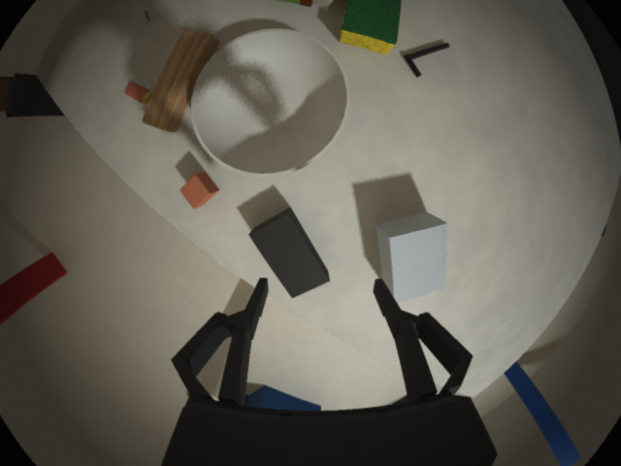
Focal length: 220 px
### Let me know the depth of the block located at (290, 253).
about 23.3 cm

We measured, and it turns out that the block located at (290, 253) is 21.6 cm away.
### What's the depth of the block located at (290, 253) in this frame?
21.6 cm

